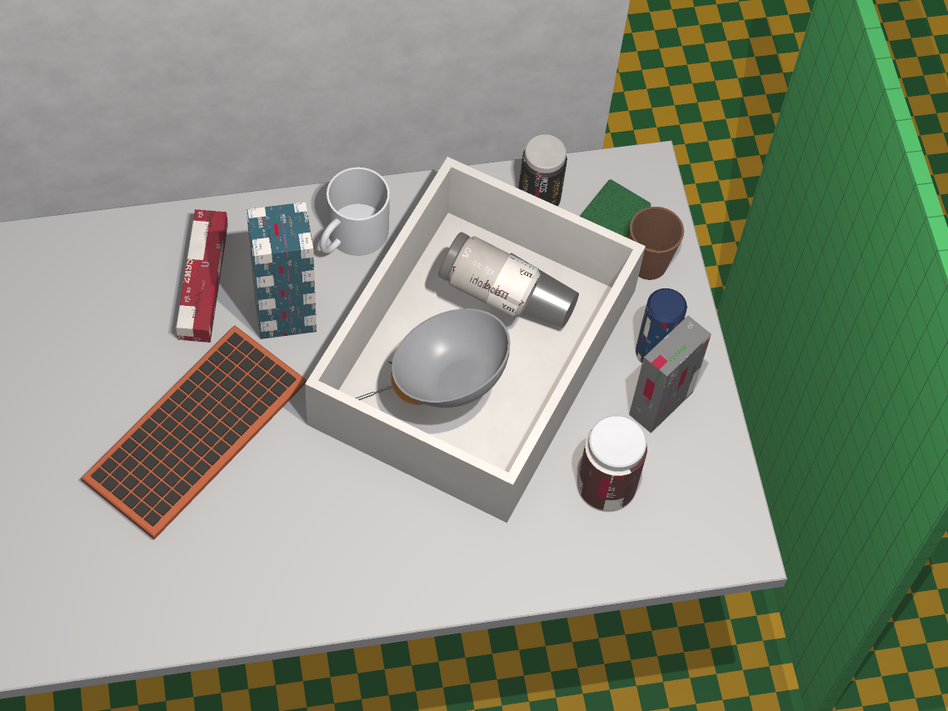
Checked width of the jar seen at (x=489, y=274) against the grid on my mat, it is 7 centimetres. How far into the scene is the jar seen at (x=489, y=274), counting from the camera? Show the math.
True size = 7.0 cm (given)
Edge pixels: (476, 298), (501, 250)
Size in the image = √((501 − 476)² + (298 − 250)²) = 54 px
Focal length ≈ 2030 px
Distance = focal length × true size / size in the image = 2030 × 7.0 / 54 = 263.1 cm
